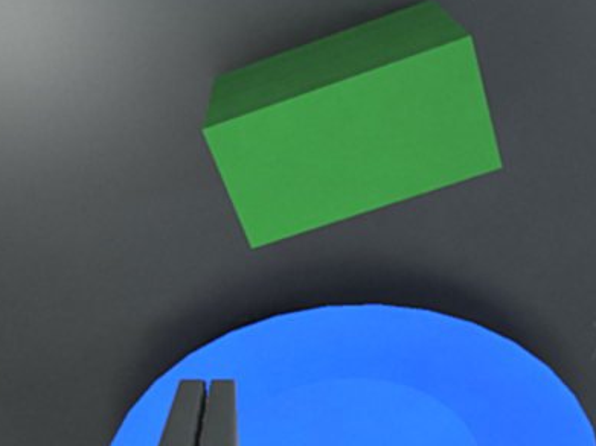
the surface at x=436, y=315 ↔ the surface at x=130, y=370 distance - 13 centimeters
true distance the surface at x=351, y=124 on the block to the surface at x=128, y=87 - 9 centimeters
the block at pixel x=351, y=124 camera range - 23 centimeters
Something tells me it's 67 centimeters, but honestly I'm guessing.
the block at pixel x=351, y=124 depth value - 23 centimeters
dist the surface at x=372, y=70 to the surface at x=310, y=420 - 18 centimeters
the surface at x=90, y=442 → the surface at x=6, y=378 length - 5 centimeters
